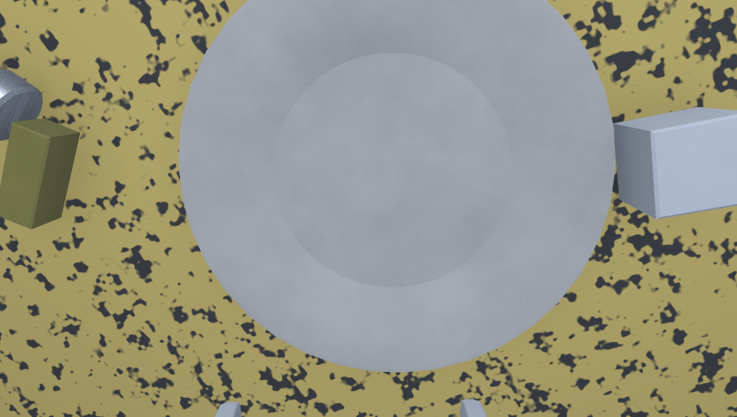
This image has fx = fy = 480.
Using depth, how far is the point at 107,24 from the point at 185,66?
Around 2 inches

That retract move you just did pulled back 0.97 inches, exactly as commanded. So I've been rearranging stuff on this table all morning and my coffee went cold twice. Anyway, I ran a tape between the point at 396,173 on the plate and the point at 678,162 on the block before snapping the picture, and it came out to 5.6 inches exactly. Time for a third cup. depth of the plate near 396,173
Around 11.1 inches

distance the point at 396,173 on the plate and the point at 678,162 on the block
5.6 inches

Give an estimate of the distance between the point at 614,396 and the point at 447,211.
Around 6.7 inches

